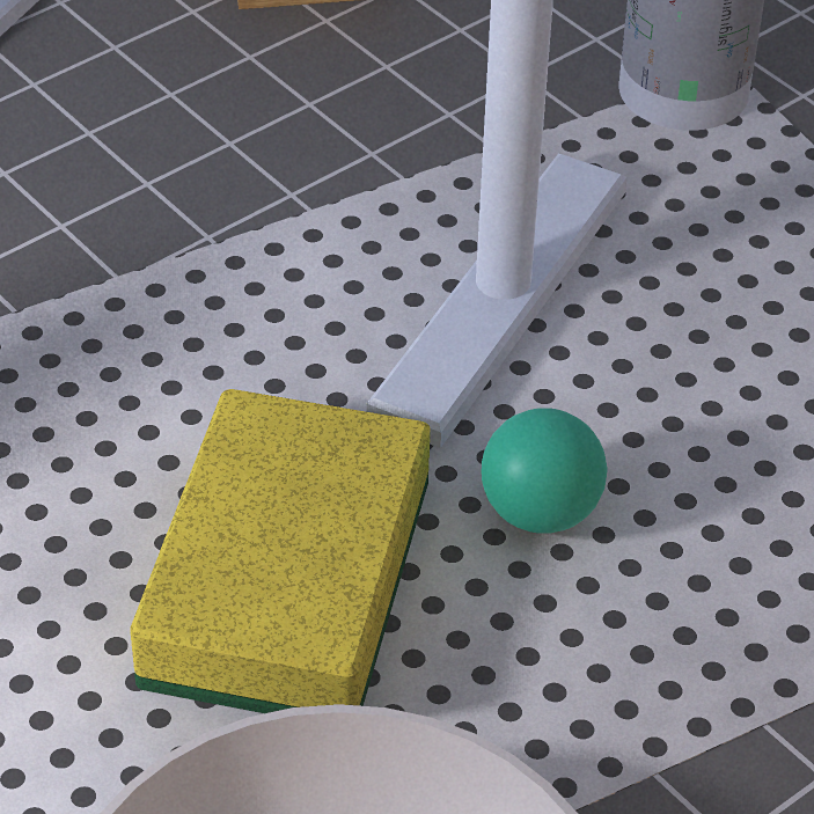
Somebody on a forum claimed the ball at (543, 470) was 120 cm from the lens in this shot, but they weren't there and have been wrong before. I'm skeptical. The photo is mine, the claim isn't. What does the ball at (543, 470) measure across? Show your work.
Depth ≈ 79.3 cm
Edge pixels: (488, 442), (598, 498)
Span in pixels = √((598 - 488)² + (498 - 442)²) = 123 px
Focal length ≈ 2360 px
Real span = depth × span in pixels / focal length = 79.3 × 123 / 2360 = 4.1 cm
